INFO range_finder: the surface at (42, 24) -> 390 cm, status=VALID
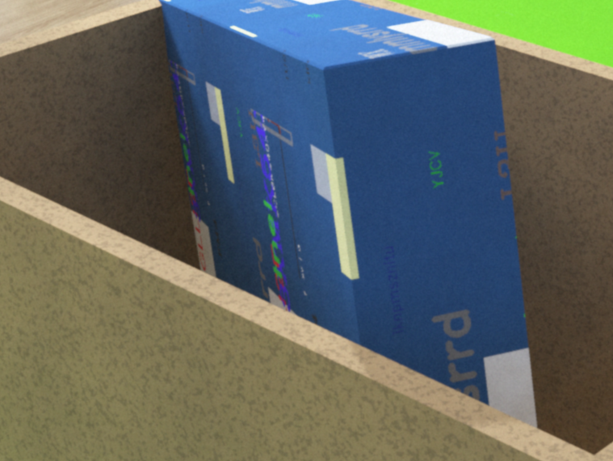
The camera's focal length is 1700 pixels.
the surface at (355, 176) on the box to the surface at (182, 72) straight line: 26.3 cm
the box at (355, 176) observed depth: 54.3 cm
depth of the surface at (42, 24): 390 cm
